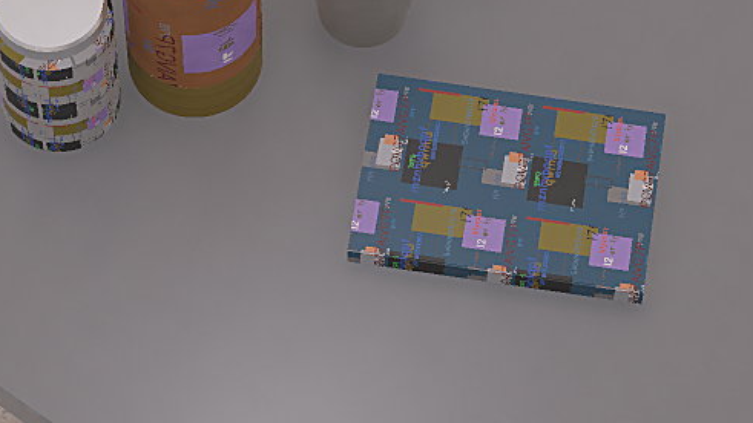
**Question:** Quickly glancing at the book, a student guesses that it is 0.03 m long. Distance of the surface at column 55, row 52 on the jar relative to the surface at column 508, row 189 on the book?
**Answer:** 0.31 m.

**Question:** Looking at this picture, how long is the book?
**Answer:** 0.19 m.

